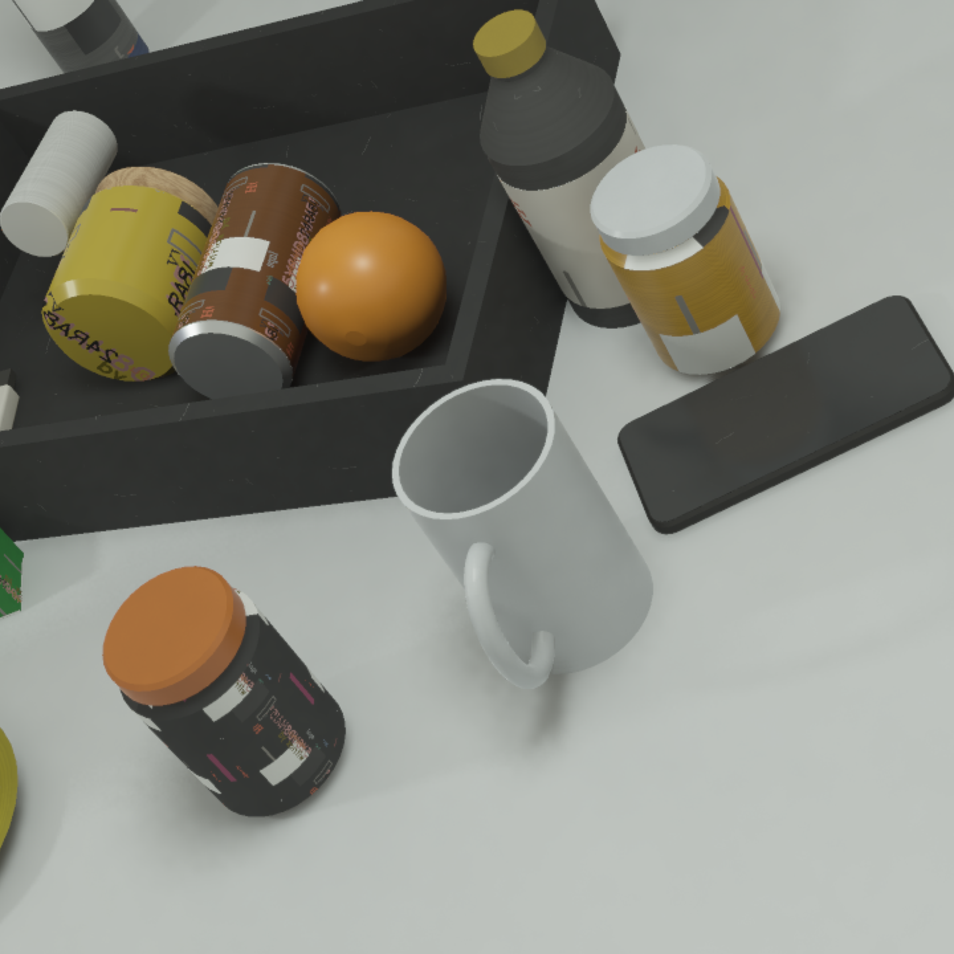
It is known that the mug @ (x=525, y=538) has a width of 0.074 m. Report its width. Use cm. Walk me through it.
True span = 7.4 cm (as stated)
No estimate is needed, so the answer is 7.4 cm.
